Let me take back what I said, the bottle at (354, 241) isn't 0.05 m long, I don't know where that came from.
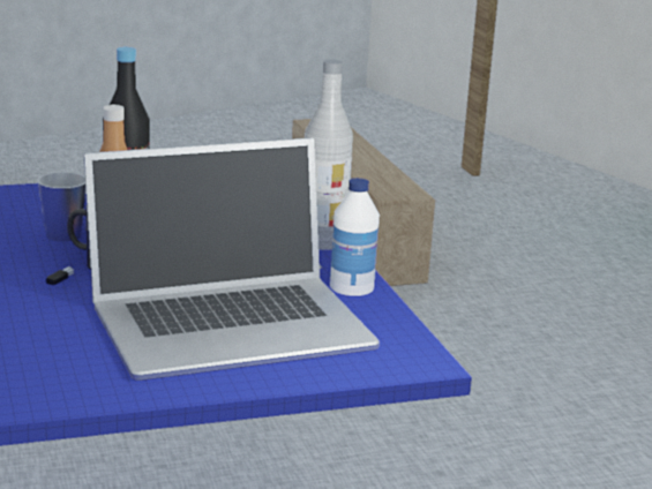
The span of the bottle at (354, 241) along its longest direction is 0.17 m.
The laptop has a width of 0.34 m.
